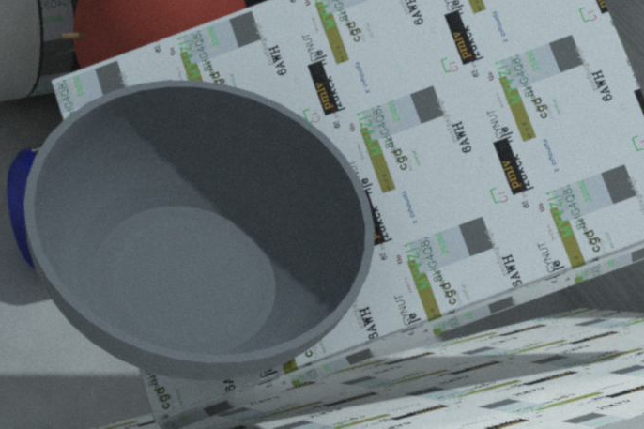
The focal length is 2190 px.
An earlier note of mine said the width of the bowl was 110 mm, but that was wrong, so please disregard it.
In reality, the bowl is 112 mm wide.
